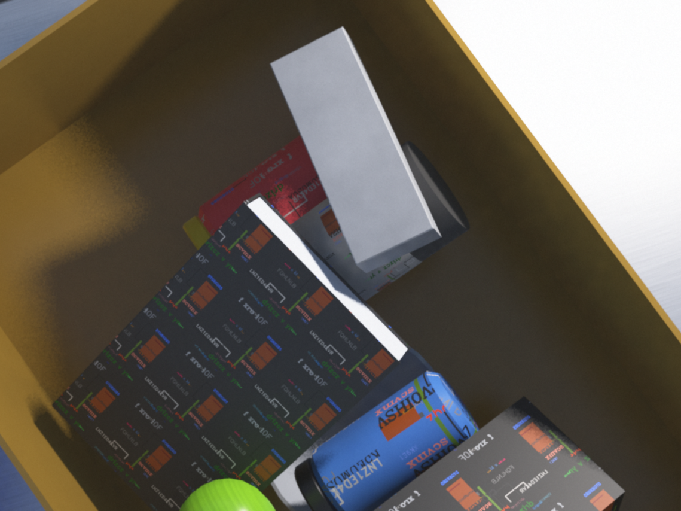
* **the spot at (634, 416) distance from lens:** 107 cm
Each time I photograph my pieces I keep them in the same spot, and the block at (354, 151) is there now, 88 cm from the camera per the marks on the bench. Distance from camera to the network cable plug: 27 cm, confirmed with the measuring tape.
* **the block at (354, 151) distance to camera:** 88 cm
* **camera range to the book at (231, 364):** 90 cm
